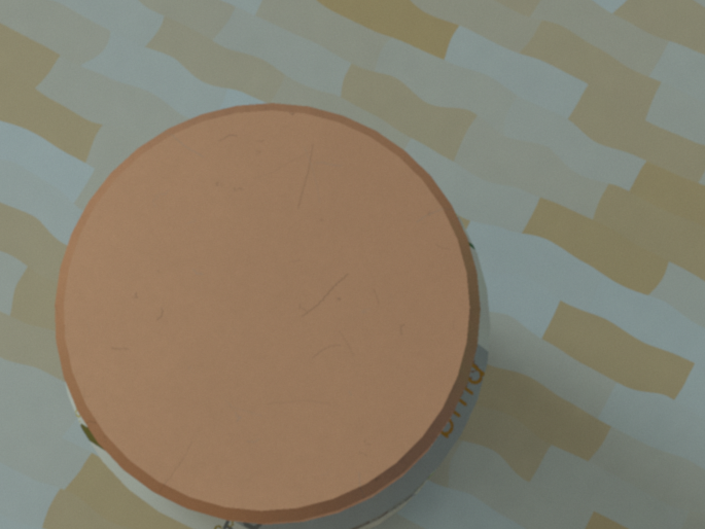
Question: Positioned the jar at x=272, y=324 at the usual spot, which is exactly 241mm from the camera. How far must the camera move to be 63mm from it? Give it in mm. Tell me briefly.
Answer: That comes to 178mm.

